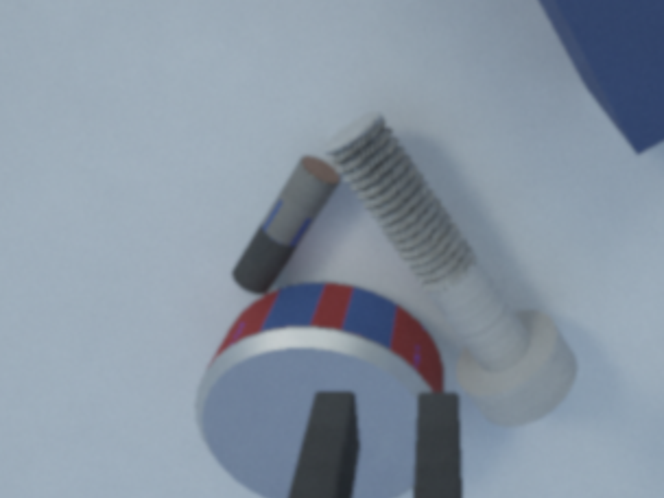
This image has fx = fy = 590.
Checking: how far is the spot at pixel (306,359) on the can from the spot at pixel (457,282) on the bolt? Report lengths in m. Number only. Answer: 0.053
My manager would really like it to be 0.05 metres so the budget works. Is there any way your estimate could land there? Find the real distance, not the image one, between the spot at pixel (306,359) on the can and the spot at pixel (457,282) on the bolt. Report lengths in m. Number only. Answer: 0.053
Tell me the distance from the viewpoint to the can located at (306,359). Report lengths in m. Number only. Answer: 0.187
